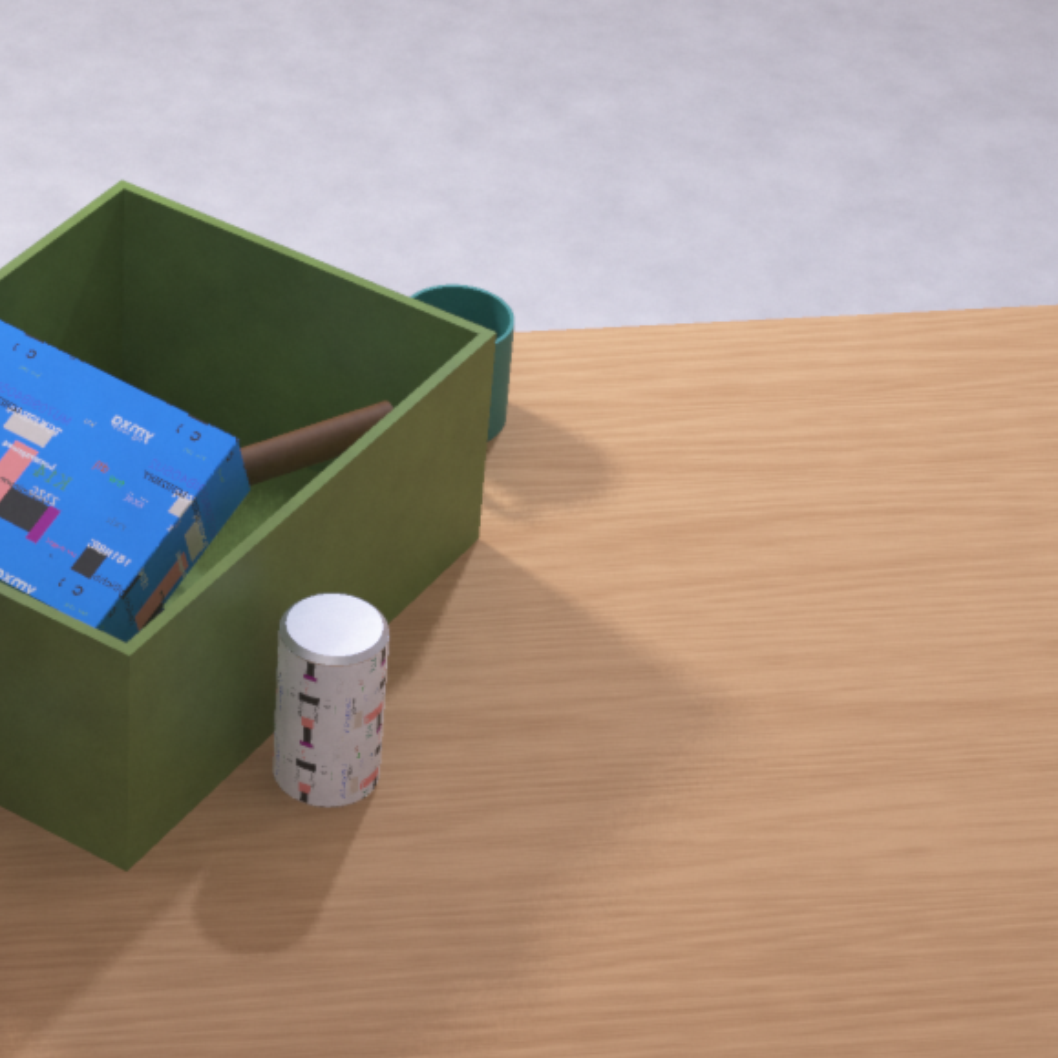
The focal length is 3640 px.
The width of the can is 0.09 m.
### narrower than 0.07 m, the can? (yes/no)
no

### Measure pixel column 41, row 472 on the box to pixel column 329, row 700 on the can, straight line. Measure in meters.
0.31 m

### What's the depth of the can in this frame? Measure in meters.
3.02 m

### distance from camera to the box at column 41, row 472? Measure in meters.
3.07 m

